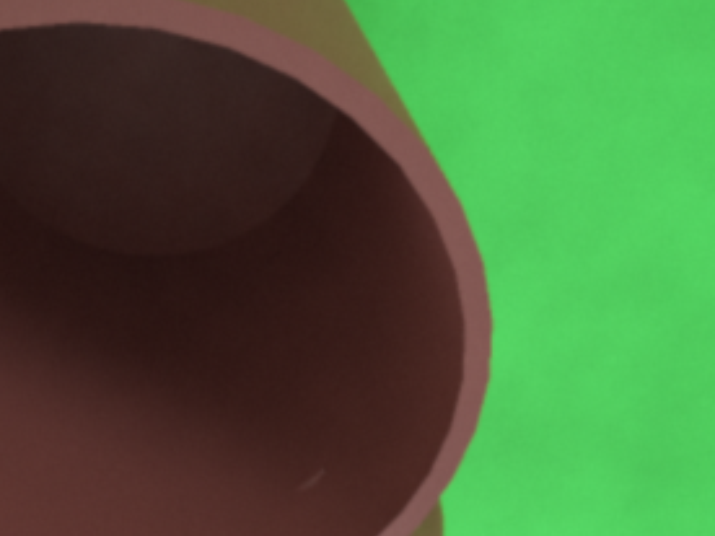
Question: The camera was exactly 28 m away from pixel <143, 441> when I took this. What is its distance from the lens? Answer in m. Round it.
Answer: I think there's been a mix-up: it looks like 0.16 m, not 28 m.

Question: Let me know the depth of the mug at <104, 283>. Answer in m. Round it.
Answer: ~0.2 m.

